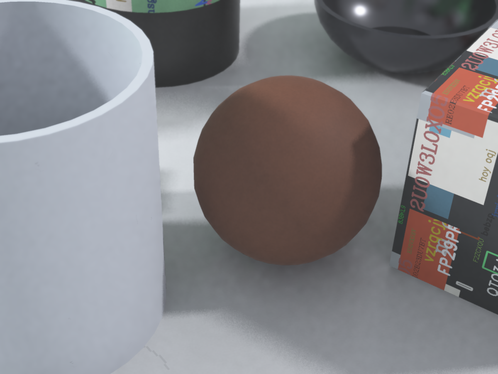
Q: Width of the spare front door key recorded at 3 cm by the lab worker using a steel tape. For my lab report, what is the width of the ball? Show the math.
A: Depth ≈ 26.0 cm
Opposite edges: (200, 205), (374, 135)
Size in pixels = √((374 - 200)² + (205 - 135)²) = 188 px
Focal length ≈ 770 px
Physical size = depth × size in pixels / focal length = 26.0 × 188 / 770 = 6.3 cm
